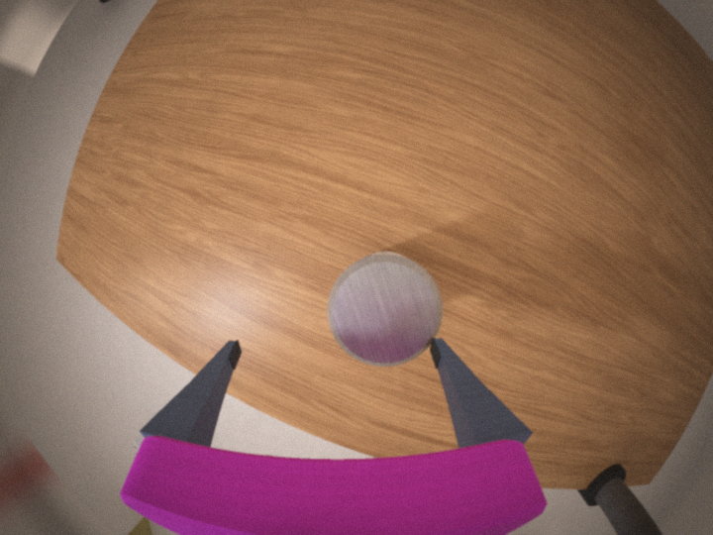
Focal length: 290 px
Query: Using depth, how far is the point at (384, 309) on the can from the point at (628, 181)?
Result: 366 millimeters.
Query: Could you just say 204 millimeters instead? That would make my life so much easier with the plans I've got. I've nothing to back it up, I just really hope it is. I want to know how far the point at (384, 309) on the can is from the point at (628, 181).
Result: 366 millimeters.
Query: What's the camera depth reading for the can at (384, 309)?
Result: 154 millimeters.
